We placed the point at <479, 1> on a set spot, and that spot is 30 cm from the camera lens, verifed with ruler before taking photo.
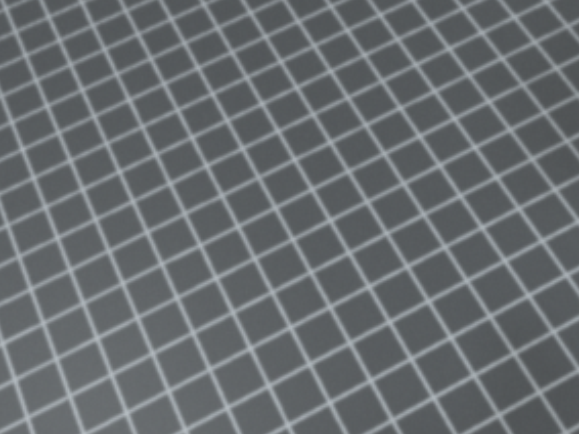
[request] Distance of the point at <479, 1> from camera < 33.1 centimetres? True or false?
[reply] True.
